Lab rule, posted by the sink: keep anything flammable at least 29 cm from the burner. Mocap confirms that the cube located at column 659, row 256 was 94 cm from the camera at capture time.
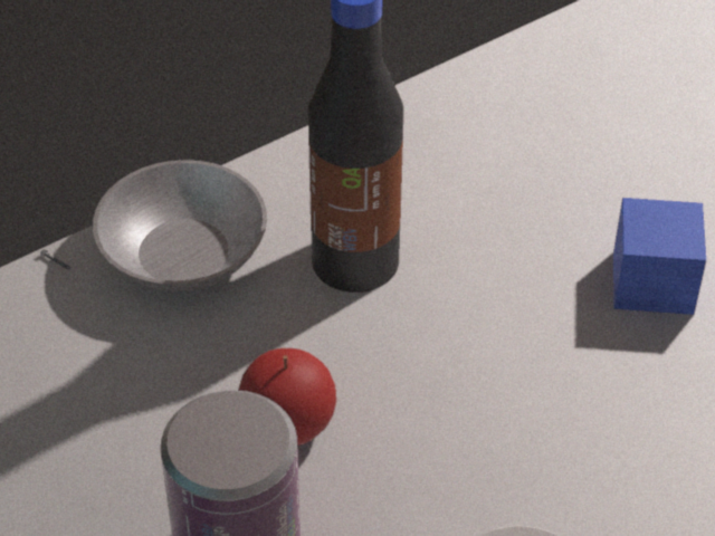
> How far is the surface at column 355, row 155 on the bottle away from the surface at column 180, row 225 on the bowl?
About 15.8 cm.
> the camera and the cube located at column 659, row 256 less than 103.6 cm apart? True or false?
True.
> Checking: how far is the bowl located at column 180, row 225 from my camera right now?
About 101.5 cm.
